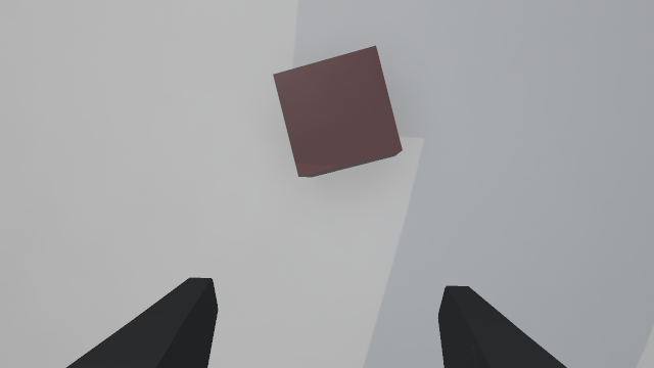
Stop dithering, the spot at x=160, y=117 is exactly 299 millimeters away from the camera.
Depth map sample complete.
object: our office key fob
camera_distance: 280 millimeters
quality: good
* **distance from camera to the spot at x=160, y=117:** 299 millimeters
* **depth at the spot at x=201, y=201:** 297 millimeters
